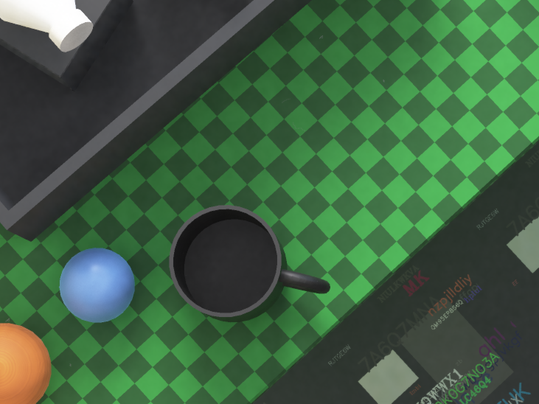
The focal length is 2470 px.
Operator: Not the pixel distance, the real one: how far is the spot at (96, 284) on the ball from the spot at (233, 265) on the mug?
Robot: 0.11 m
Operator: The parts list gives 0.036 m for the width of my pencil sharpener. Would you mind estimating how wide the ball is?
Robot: 0.06 m
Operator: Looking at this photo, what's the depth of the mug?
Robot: 1.91 m
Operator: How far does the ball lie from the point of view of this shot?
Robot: 1.85 m
